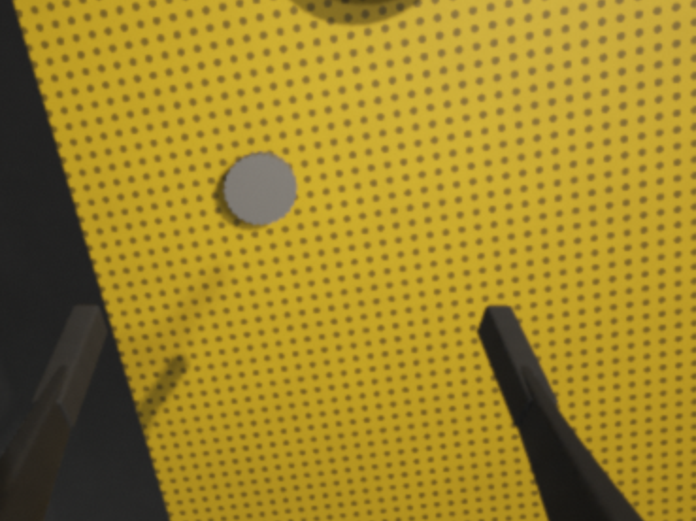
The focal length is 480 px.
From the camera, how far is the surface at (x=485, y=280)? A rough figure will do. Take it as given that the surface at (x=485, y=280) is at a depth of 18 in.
18 in
